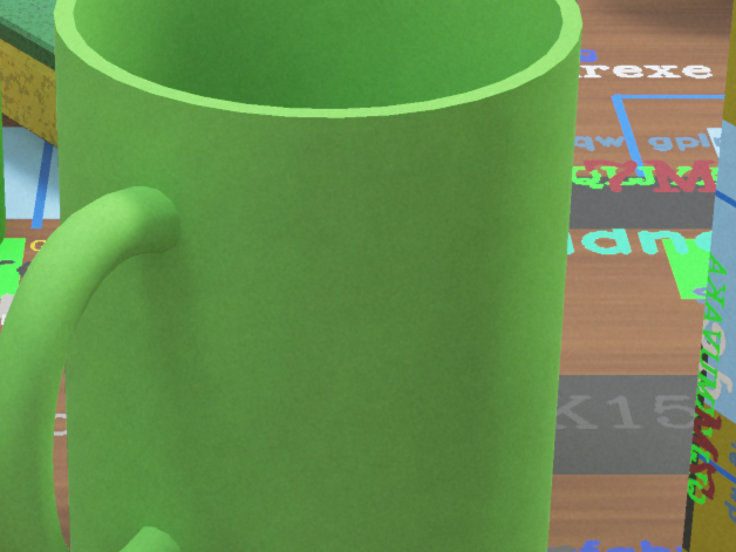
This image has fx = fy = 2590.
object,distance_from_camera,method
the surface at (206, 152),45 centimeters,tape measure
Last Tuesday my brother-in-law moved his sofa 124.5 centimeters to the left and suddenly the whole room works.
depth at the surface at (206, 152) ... 45 centimeters
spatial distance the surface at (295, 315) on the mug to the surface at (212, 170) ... 3.1 centimeters
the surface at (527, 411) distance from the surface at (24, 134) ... 28.2 centimeters
